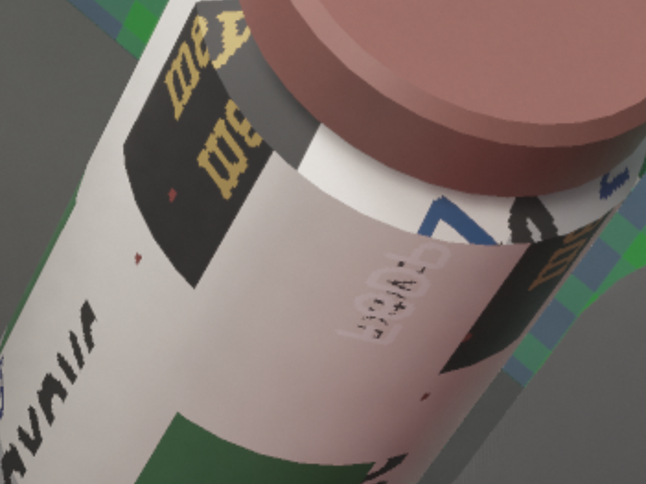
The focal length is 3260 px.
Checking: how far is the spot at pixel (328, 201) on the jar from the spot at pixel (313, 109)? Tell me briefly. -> About 1.2 centimetres, straight-line.
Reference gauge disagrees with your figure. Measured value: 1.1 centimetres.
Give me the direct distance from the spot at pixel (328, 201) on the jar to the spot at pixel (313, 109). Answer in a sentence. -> That's given as 1.1 centimetres.
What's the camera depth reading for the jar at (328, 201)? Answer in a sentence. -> It's 36 centimetres away.
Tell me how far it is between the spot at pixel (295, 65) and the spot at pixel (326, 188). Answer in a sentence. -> It comes to 1.5 centimetres.
